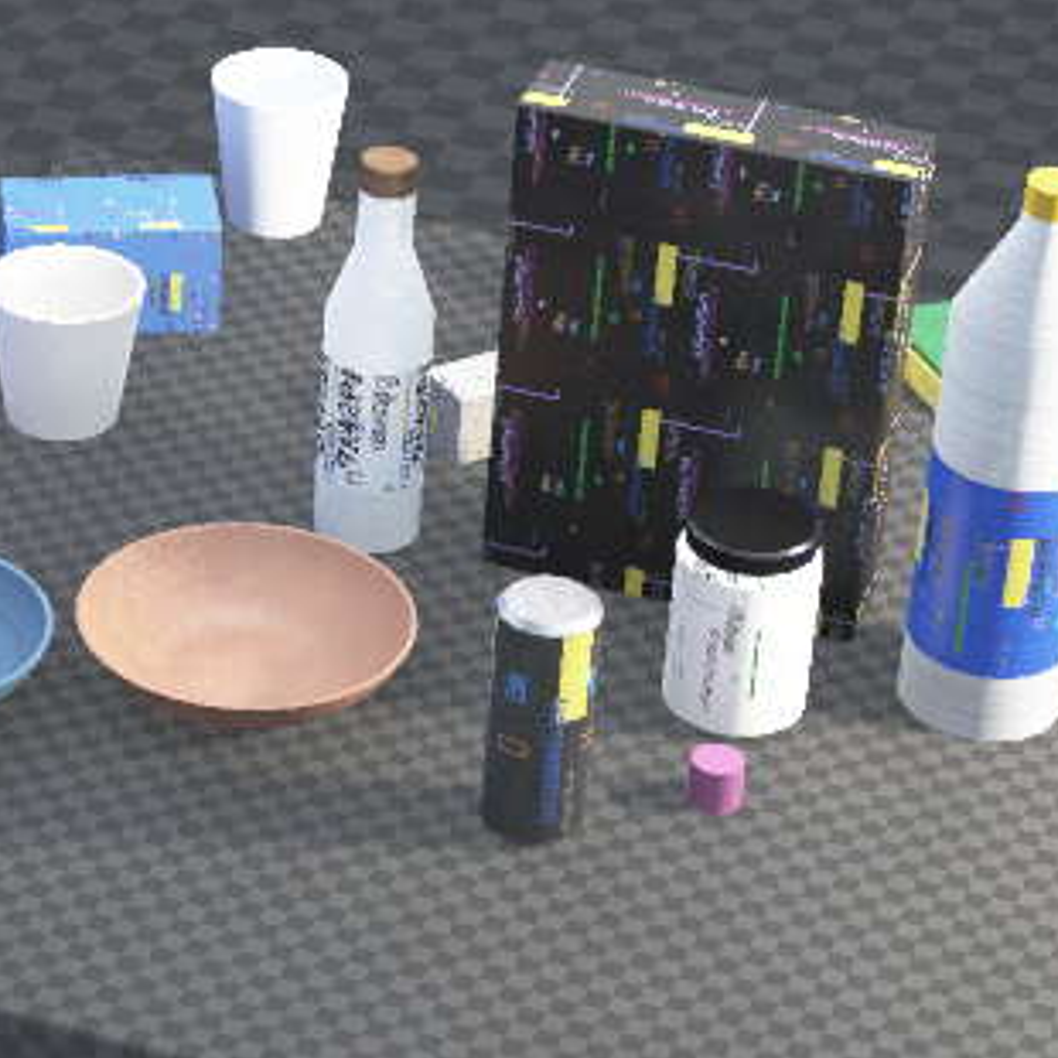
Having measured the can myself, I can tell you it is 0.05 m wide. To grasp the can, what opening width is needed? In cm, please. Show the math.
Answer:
Actual span ≈ 5.0 cm (from the question)
So the width is 5.0 cm.
